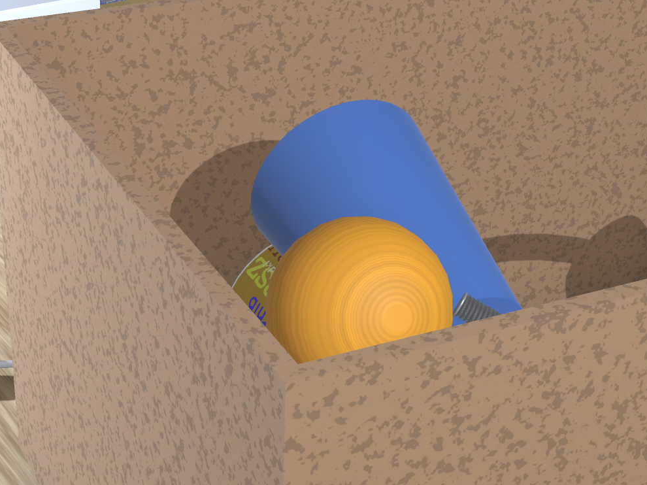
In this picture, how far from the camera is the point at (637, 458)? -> Estimated at 48.6 cm.
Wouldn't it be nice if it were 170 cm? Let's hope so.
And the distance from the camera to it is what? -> About 48.6 cm from the camera.
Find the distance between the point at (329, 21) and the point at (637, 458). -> Close to 29.8 cm.
